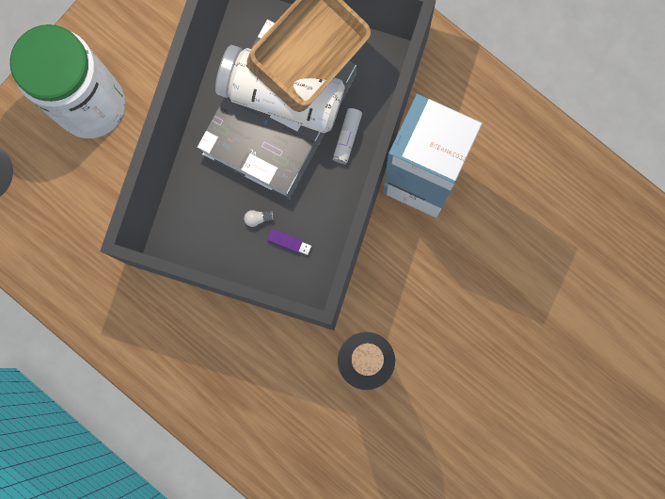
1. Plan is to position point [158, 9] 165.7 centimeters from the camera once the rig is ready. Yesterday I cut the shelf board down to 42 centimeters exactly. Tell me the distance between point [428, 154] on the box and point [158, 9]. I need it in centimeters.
The distance from point [428, 154] on the box to point [158, 9] is 43.7 centimeters.
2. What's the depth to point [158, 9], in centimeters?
Point [158, 9] sits 109.9 centimeters from the camera.
